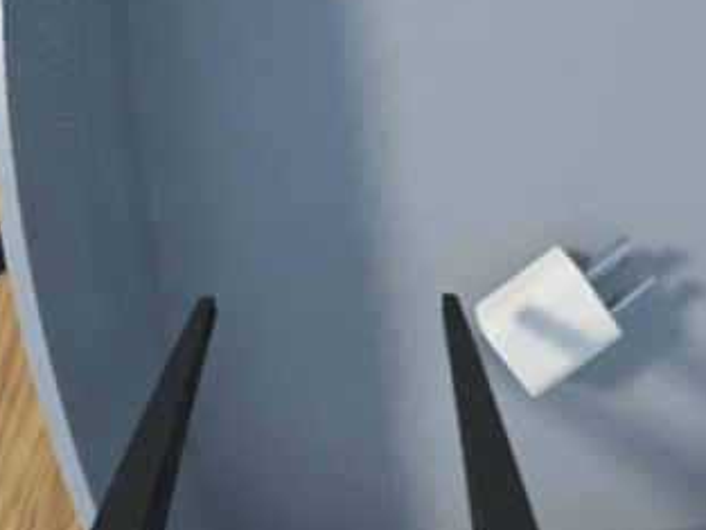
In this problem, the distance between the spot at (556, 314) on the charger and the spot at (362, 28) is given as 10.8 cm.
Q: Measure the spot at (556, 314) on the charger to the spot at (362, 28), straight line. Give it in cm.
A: Using the given value, 10.8 cm.
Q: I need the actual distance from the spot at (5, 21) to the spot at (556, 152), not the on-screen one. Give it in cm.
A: It comes to 16.8 cm.
